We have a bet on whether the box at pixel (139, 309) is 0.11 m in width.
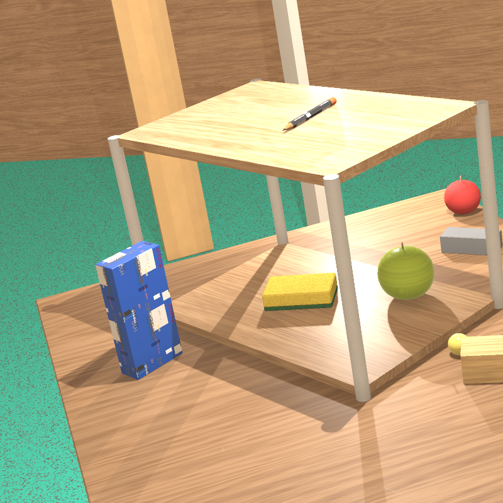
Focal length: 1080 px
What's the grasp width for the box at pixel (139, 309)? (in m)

That'd be about 0.09 m.

